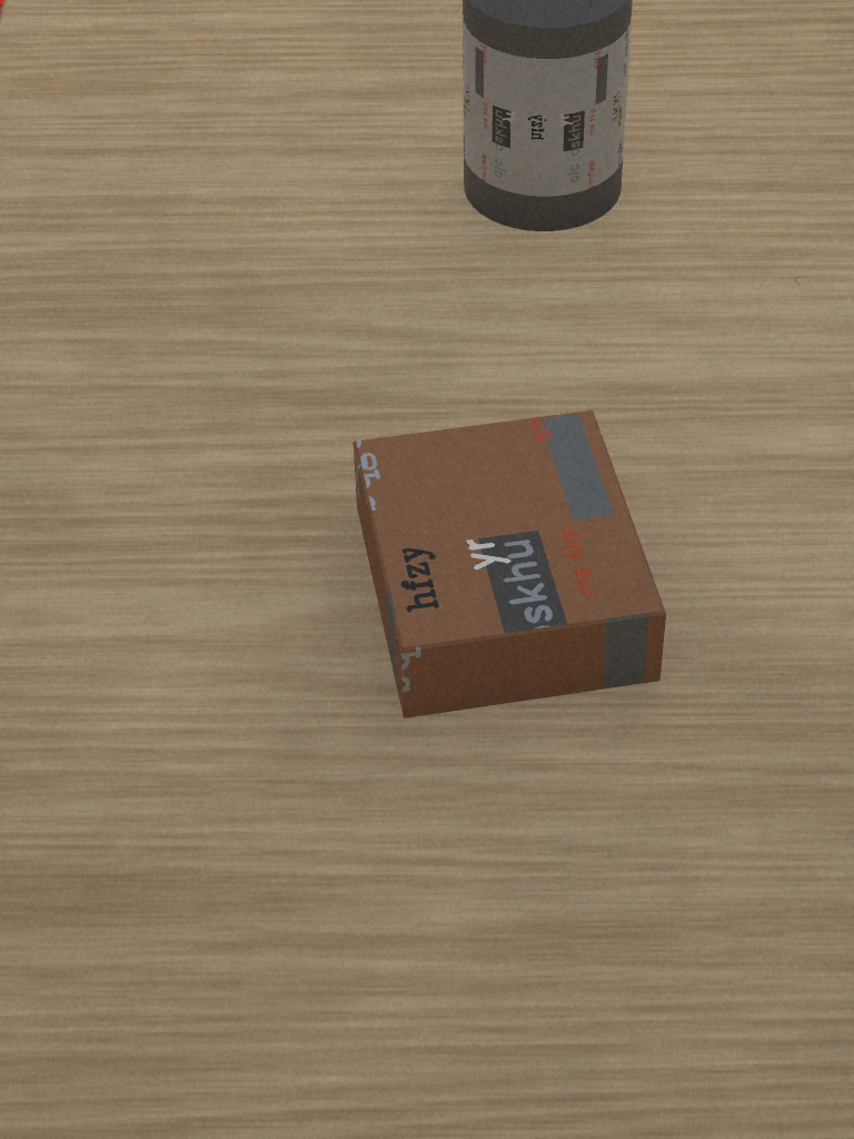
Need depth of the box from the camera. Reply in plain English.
Somewhere near 561 millimetres.
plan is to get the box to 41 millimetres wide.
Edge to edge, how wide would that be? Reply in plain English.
My estimate is 76 millimetres.
